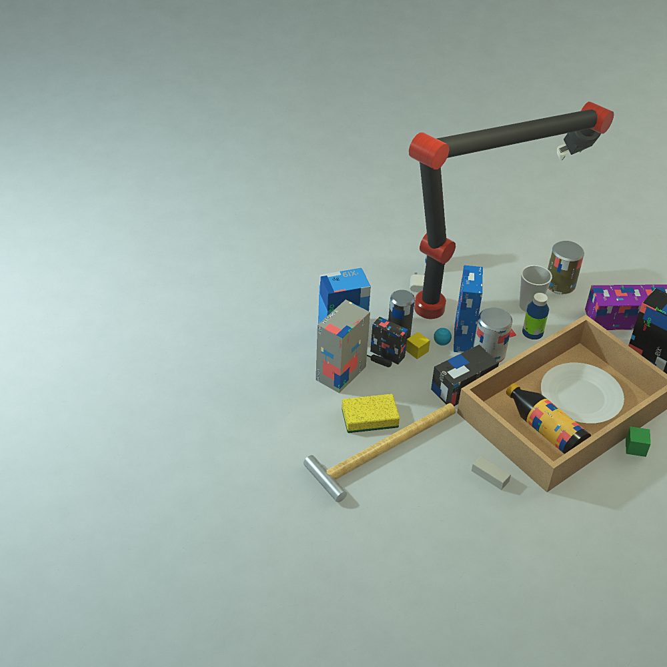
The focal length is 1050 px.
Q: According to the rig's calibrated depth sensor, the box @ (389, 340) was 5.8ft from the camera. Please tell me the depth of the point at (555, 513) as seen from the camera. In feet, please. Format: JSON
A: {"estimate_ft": 5.2}
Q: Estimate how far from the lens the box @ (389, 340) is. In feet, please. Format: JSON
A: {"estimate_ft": 5.8}
